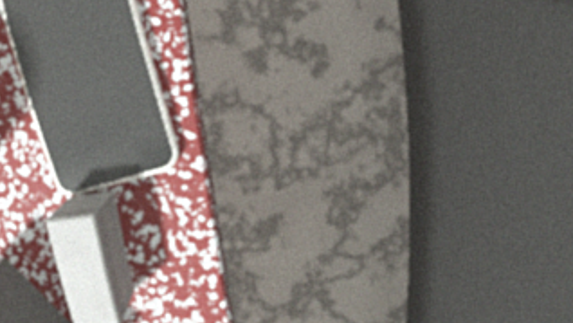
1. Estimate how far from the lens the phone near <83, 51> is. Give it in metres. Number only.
0.219
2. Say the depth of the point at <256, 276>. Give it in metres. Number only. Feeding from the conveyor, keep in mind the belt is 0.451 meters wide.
0.944
